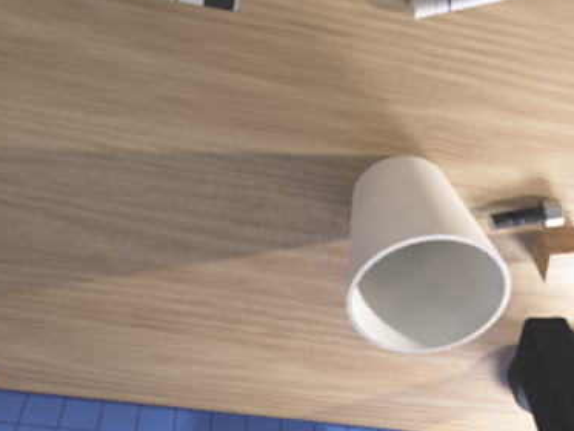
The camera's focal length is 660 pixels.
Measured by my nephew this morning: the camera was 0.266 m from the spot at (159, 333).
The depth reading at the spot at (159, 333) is 0.266 m.
